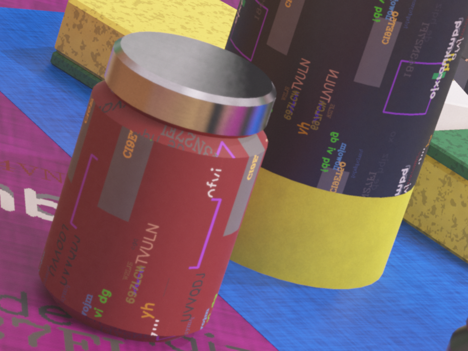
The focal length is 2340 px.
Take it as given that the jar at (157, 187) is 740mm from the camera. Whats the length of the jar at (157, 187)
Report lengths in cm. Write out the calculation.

Depth = 74.0 cm (your figure)
Endpoints: (107, 333), (205, 42)
Size in pixels = sqrt((205 - 107)^2 + (333 - 42)^2) = 307 px
Physical size = depth * size in pixels / focal length = 74.0 * 307 / 2340 = 9.7 cm
